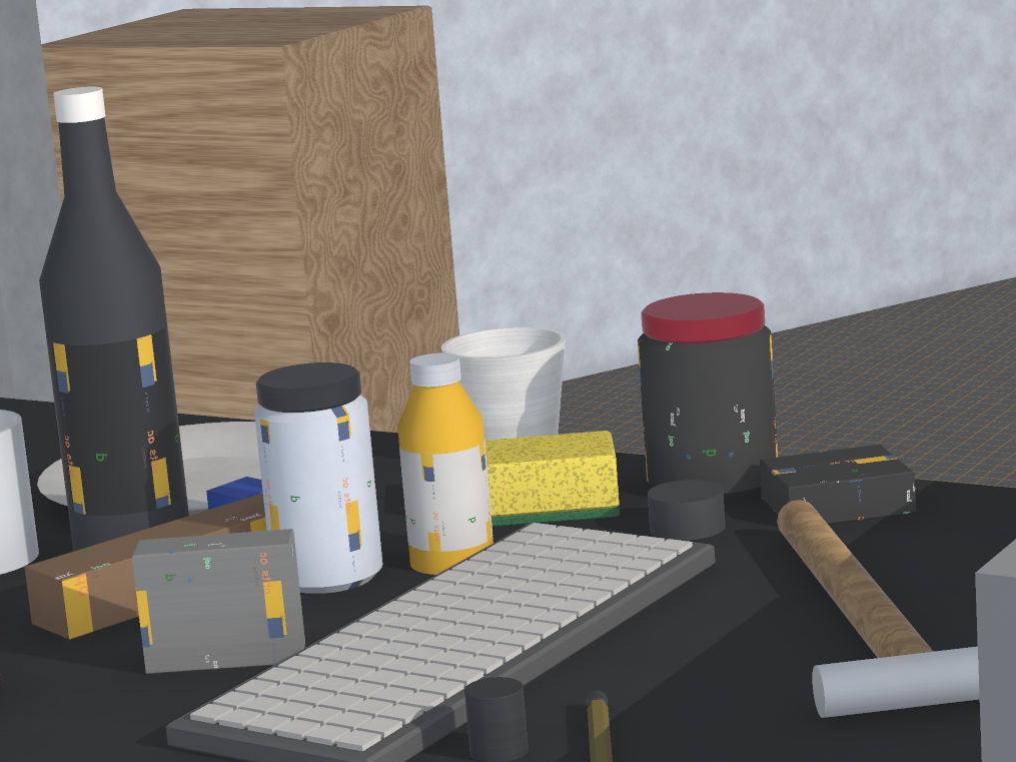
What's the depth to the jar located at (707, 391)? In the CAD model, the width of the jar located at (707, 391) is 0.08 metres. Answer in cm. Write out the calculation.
Physical span = 8.0 cm (given)
Edge pixels: (641, 400), (773, 392)
Span in the image = √((773 - 641)² + (400 - 392)²) = 132 px
Focal length ≈ 2740 px
Depth = focal length × physical span / span in the image = 2740 × 8.0 / 132 = 166.1 cm
